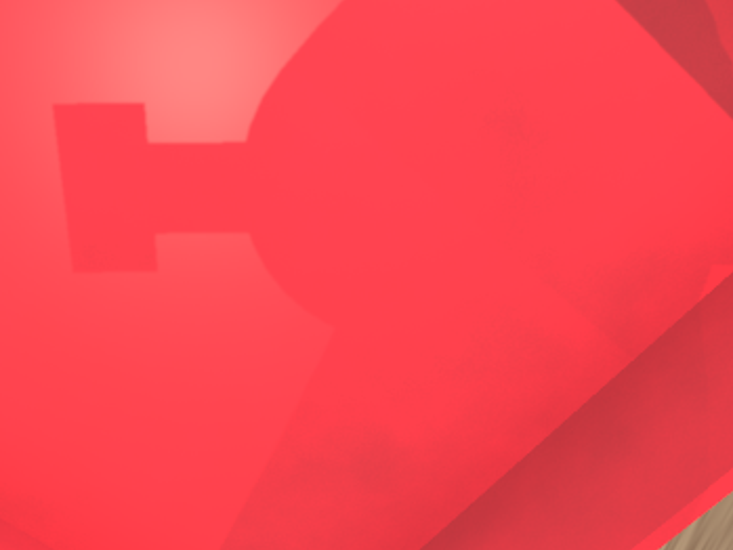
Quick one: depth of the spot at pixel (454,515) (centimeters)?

27.7 centimeters

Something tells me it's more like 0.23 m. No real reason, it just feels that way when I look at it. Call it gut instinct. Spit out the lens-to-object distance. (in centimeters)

27.7 centimeters

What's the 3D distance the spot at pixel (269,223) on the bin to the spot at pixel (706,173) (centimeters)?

12.1 centimeters

